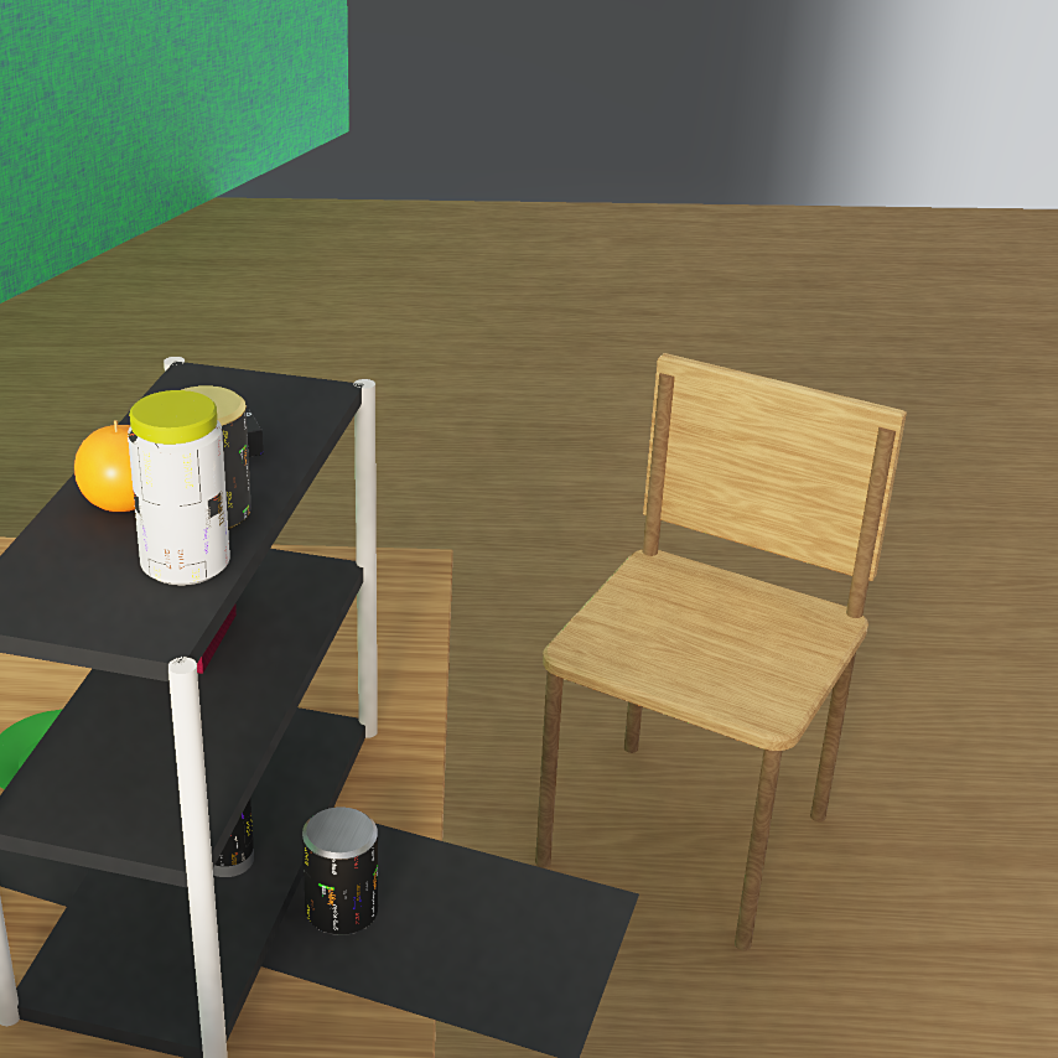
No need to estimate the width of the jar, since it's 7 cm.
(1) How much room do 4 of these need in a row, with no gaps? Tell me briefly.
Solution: It works out to 28 cm.
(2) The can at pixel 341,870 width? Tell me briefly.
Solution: The physical width of the can at pixel 341,870 comes out to 7 cm.
